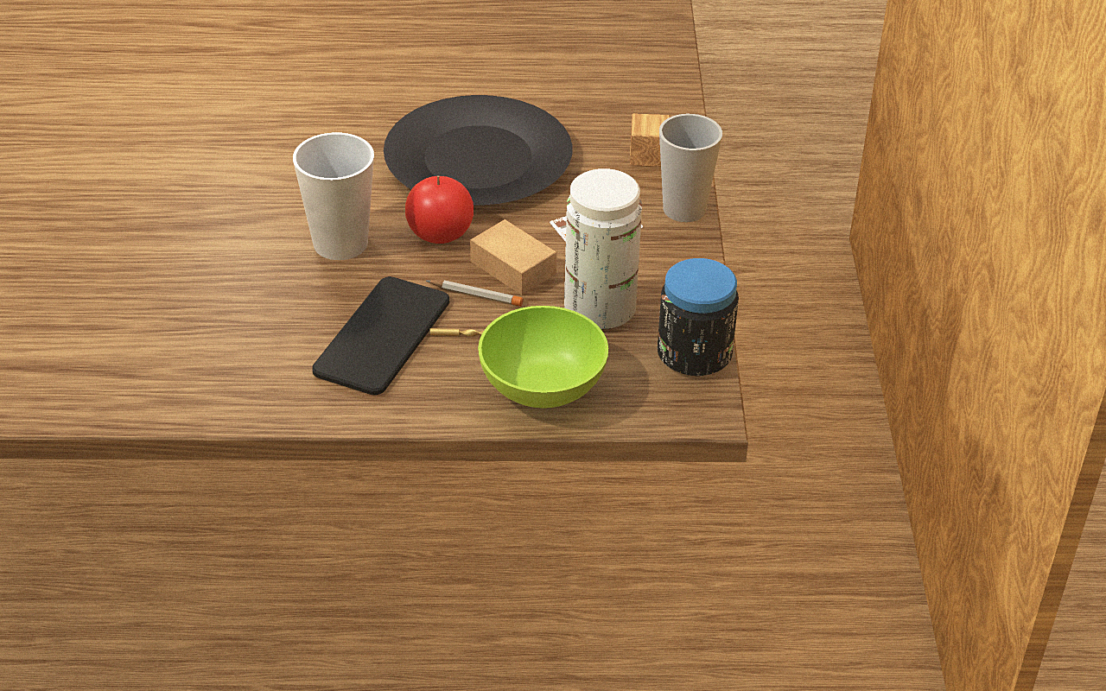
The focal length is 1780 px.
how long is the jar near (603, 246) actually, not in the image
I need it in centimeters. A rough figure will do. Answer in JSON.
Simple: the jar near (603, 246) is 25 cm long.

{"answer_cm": 25}

